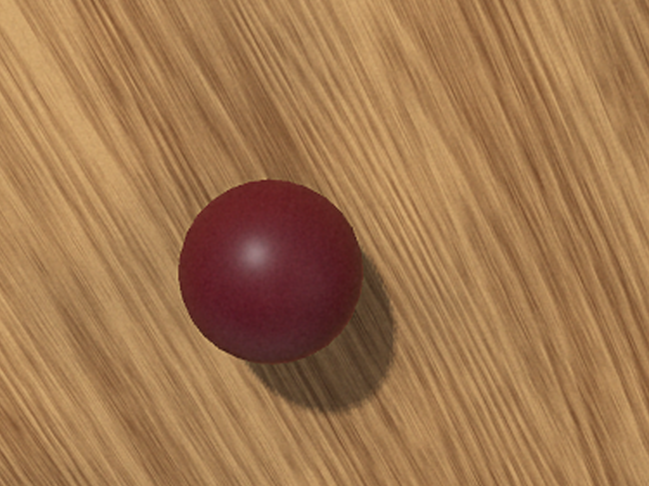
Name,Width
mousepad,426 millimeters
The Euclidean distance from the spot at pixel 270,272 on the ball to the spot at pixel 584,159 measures 88 millimeters.
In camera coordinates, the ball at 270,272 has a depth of 178 millimeters.
